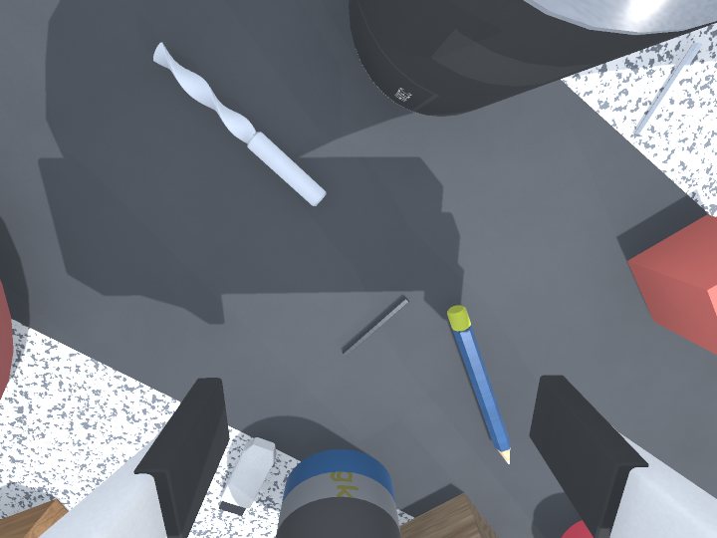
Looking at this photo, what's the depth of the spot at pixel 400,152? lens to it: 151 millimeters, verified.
151 millimeters

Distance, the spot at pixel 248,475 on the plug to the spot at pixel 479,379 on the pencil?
about 133 millimeters

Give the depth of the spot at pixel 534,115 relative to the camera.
about 148 millimeters

